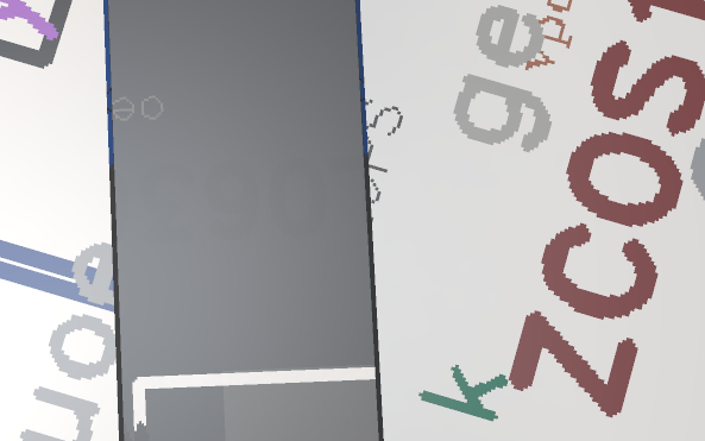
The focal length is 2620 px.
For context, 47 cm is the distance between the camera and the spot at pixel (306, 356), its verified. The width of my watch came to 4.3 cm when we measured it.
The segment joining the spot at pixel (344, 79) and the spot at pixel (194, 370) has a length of 6 cm.
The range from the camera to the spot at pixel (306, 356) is 47 cm.
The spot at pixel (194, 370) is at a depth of 46.8 cm.
